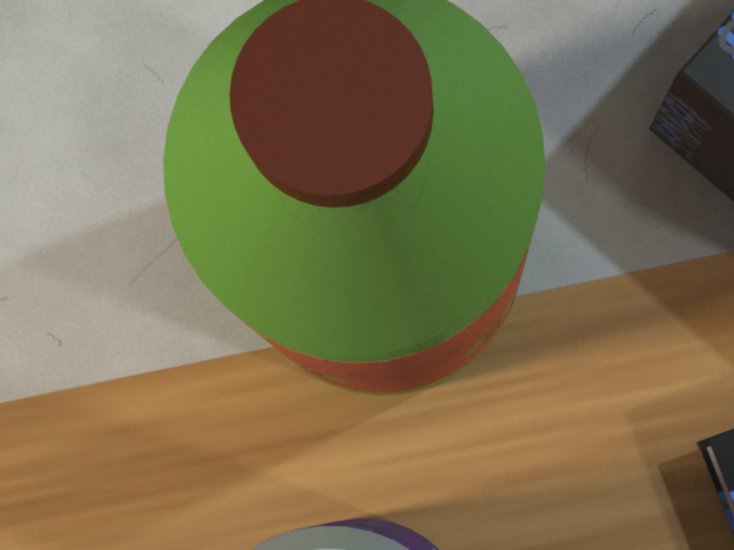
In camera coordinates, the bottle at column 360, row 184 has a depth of 0.297 m.
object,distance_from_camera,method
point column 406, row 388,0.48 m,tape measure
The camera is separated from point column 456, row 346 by 0.41 m.
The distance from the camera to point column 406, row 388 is 0.48 m.
